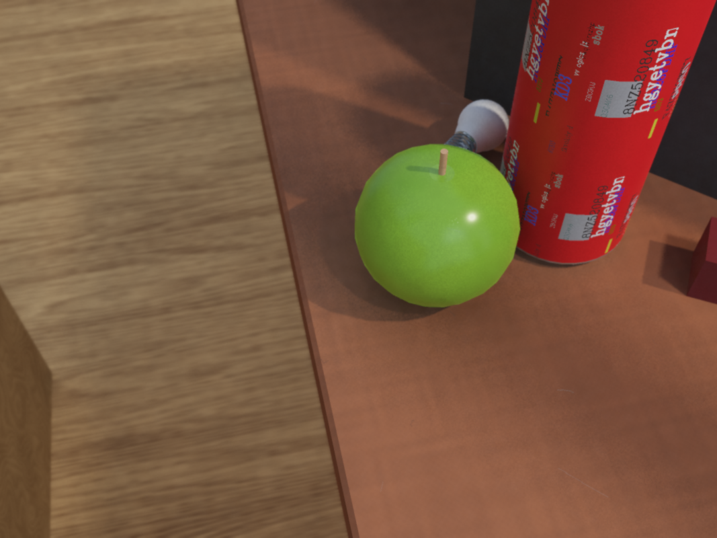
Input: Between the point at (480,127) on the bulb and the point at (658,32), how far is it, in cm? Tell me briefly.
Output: Around 11.7 cm, point to point.
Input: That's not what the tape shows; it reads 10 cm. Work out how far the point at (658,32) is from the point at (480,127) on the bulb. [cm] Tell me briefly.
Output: Straight line: 10 cm.
